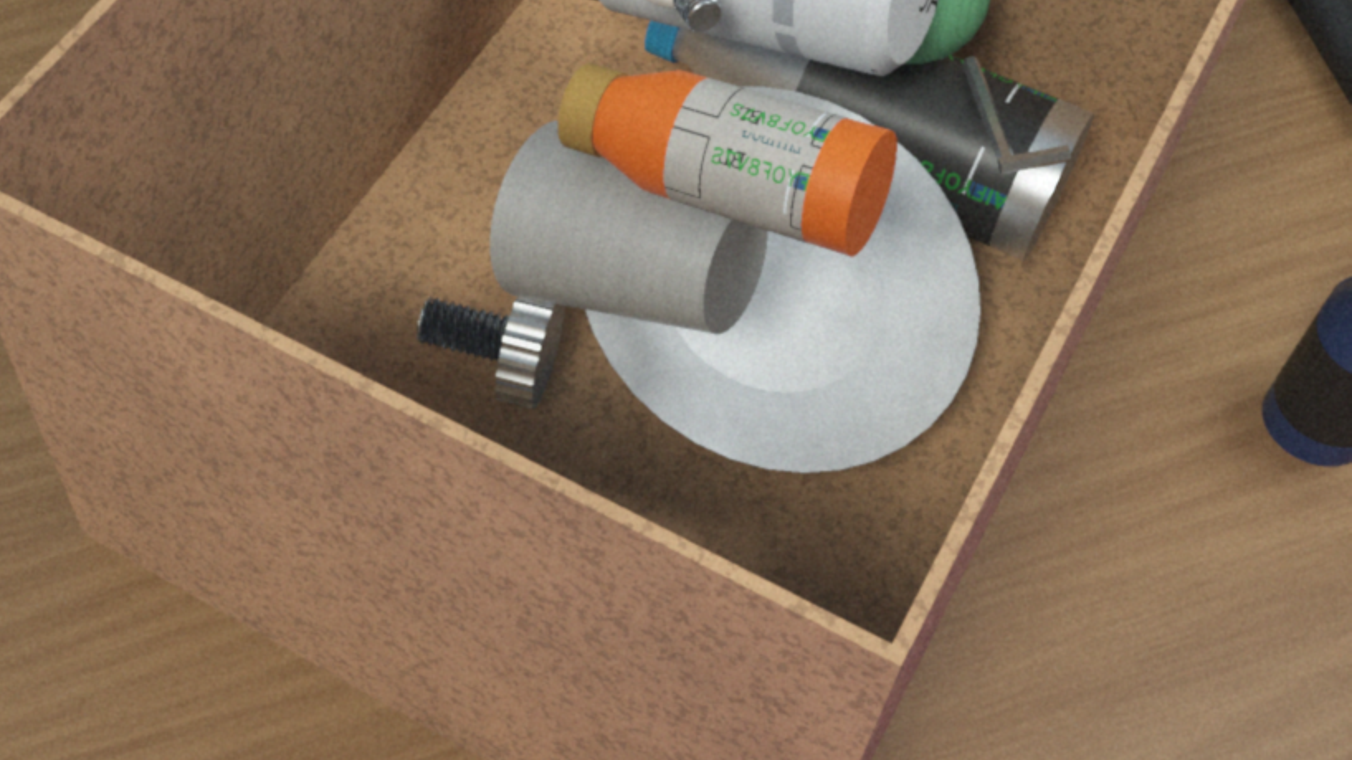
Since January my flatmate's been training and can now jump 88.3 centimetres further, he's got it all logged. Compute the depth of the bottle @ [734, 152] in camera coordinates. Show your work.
Physical size ≈ 11.2 cm
Edge pixels: (561, 103), (886, 198)
Size in pixels = √((886 − 561)² + (198 − 103)²) = 339 px
Focal length ≈ 1810 px
Depth = focal length × physical size ÷ size in pixels = 1810 × 11.2 ÷ 339 = 59.8 cm
